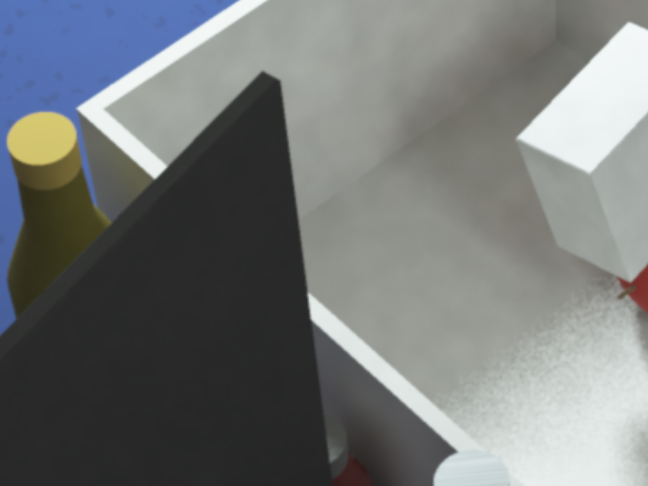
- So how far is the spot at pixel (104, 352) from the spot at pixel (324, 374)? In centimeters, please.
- roughly 33.1 centimetres
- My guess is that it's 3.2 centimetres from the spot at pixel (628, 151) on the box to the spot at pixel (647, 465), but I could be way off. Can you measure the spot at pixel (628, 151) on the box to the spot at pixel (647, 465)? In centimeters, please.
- roughly 16.5 centimetres
